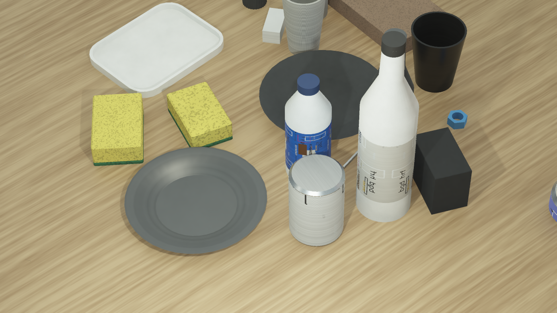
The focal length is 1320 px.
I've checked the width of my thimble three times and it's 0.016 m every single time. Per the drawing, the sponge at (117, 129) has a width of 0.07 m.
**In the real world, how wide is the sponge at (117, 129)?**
0.07 m

